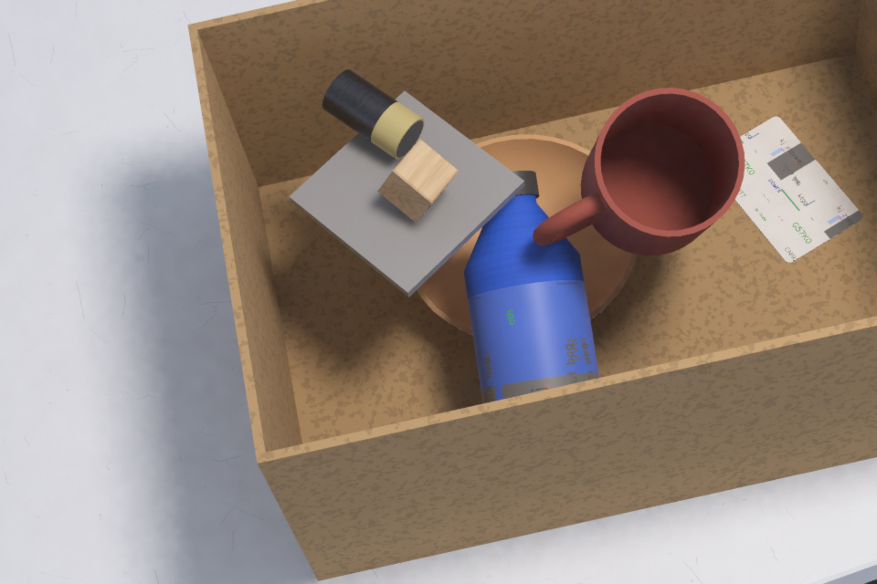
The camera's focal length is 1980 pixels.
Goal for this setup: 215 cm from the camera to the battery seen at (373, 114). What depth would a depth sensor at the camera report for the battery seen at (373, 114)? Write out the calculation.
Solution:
Real size ≈ 5.4 cm
Edge pixels: (330, 85), (415, 142)
Size in the image = √((415 − 330)² + (142 − 85)²) = 102 px
Depth = focal length × real size ÷ size in the image = 1980 × 5.4 ÷ 102 = 104.8 cm
